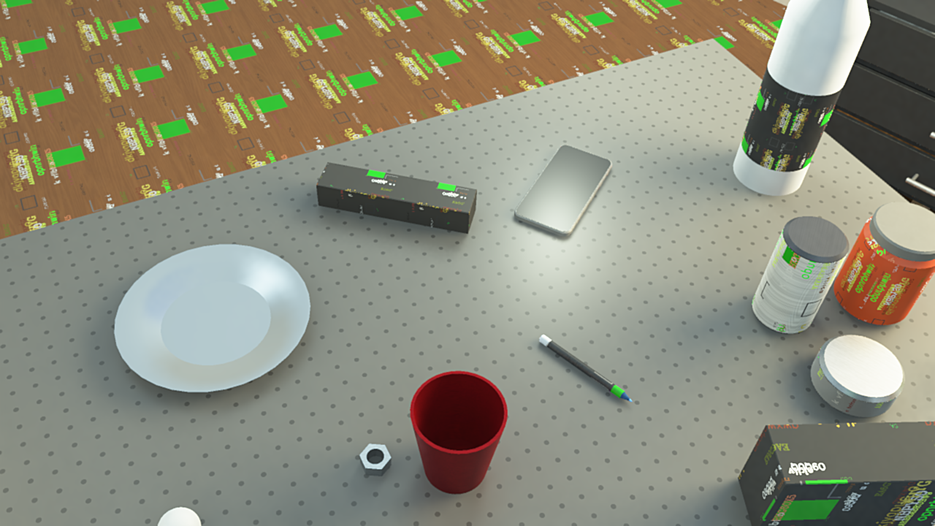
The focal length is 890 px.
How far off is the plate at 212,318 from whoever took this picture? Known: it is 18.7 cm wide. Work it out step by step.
Real span = 18.7 cm (as stated)
Endpoints: (115, 333), (309, 303)
Span in pixels = √((309 - 115)² + (333 - 303)²) = 196 px
Distance = focal length × real span / span in pixels = 890 × 18.7 / 196 = 84.9 cm
